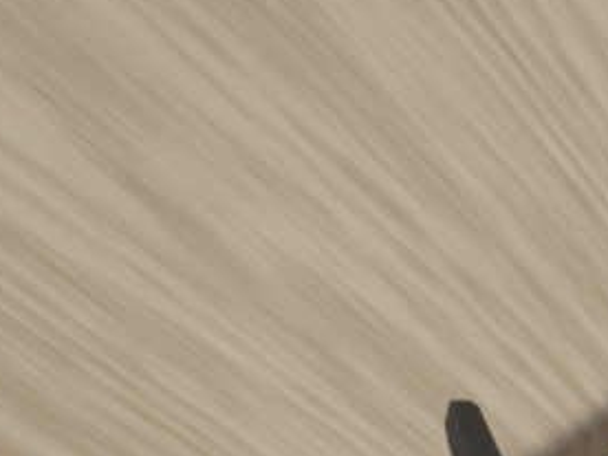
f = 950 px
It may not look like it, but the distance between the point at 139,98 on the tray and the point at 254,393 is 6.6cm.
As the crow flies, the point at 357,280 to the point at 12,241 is 6.2cm.
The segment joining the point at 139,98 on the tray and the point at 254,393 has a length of 6.6cm.
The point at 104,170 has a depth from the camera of 15.2cm.
